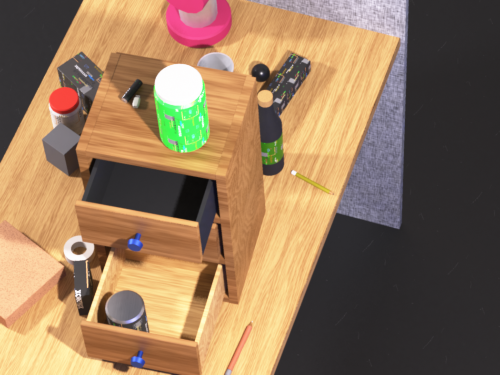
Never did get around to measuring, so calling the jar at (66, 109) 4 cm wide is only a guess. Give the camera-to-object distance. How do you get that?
True span ≈ 6.5 cm
Edges: (51, 114), (82, 108)
Apparent span = √((82 - 51)² + (114 - 108)²) = 32 px
Focal length ≈ 1930 px
Distance from the camera = focal length · true span / apparent span = 1930 · 6.5 / 32 = 392.0 cm
